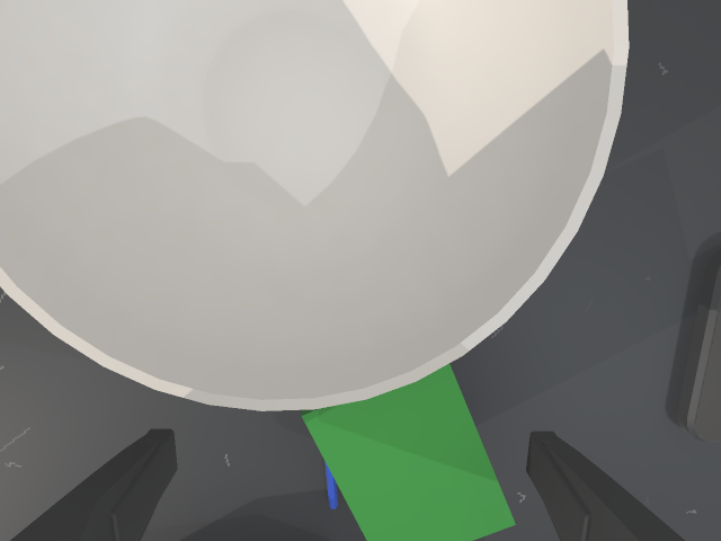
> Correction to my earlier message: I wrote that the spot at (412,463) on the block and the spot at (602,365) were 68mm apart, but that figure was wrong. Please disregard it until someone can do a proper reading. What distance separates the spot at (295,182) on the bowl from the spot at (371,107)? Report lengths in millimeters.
33mm.
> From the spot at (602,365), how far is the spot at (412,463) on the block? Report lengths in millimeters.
91mm.
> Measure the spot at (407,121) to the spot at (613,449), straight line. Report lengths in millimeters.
150mm.
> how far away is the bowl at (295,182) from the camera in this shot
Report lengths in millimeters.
141mm.
